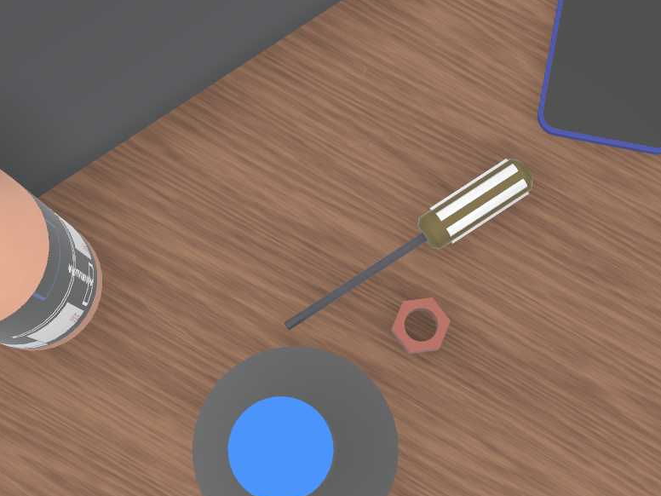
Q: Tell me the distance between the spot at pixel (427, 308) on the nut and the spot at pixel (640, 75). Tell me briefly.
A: I'd say 0.164 m.
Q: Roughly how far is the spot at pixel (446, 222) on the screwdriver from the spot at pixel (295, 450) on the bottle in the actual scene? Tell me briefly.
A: Looks like 0.31 m.
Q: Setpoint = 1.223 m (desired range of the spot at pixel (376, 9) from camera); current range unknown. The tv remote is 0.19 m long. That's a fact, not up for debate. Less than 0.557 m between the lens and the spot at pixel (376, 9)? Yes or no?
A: No.
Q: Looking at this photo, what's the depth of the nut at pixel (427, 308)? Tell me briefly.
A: Roughly 0.681 m.
